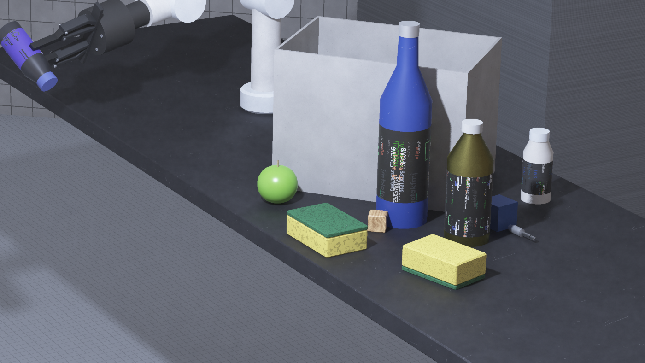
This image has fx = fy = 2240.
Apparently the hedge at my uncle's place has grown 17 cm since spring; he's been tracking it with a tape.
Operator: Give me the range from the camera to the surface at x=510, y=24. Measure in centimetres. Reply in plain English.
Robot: Seen from the camera, the surface at x=510, y=24 lies at a depth of 483 cm.
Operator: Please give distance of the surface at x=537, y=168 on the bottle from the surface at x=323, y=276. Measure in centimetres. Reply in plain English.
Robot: Measured in 3D, the distance from the surface at x=537, y=168 on the bottle to the surface at x=323, y=276 is 43 cm.
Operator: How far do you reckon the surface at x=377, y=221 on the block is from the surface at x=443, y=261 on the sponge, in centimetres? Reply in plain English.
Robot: As the crow flies, the surface at x=377, y=221 on the block to the surface at x=443, y=261 on the sponge is 21 cm.
